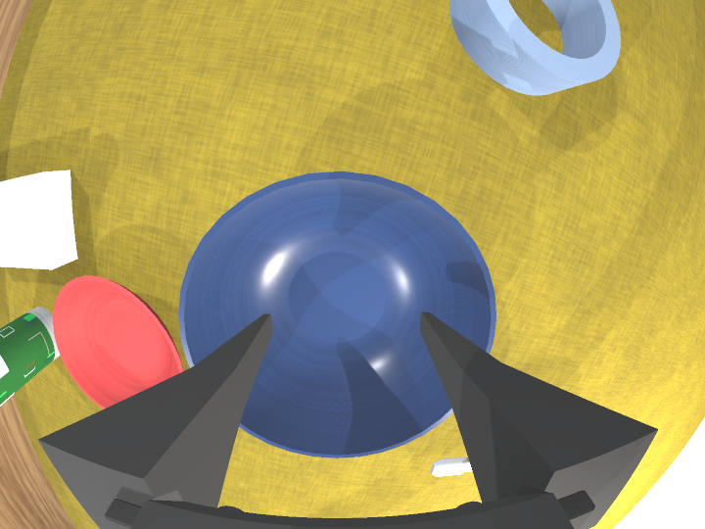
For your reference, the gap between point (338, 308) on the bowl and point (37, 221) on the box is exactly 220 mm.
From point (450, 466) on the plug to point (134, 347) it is 282 mm.
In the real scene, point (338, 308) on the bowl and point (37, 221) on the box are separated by 220 mm, point to point.
